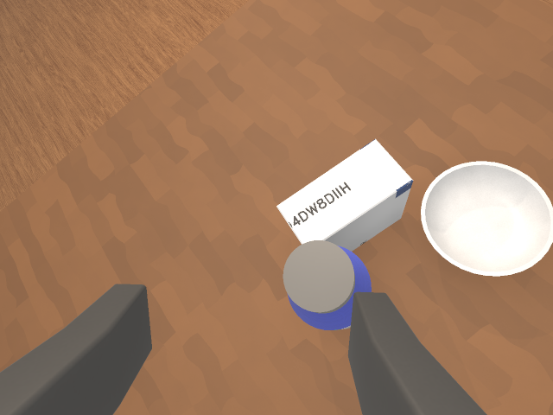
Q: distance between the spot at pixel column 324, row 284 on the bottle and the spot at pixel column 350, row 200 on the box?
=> 8.1 centimeters
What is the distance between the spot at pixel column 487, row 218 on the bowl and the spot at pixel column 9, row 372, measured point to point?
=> 28.7 centimeters
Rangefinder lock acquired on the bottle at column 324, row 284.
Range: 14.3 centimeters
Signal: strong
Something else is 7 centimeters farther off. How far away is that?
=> 21.3 centimeters
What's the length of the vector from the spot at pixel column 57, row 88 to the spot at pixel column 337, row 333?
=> 183.9 centimeters
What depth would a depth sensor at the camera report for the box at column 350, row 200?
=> 21.1 centimeters
